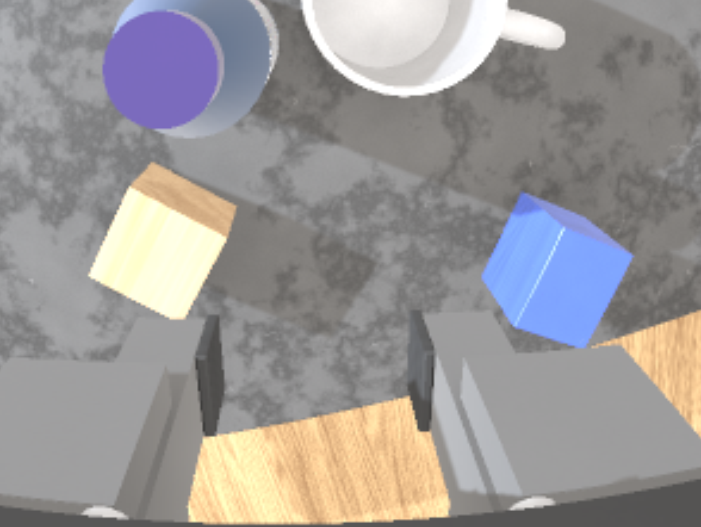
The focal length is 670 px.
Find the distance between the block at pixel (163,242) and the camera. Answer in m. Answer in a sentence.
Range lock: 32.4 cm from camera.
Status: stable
The block at pixel (163,242) is at a depth of 0.324 m.
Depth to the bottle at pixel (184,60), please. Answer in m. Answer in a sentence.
The bottle at pixel (184,60) sits 0.184 m from the camera.
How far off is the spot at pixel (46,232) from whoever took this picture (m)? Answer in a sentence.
Along the camera's viewing axis, the spot at pixel (46,232) is 0.373 m out.
